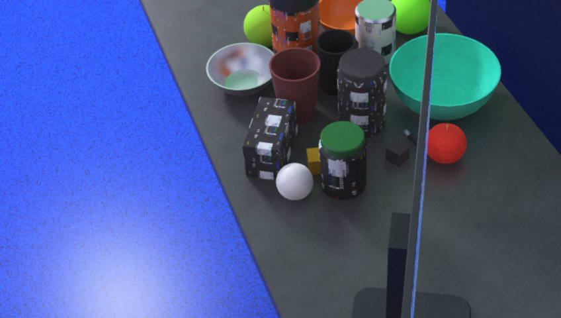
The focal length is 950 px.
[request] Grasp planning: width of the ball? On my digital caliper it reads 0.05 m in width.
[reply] 0.05 m
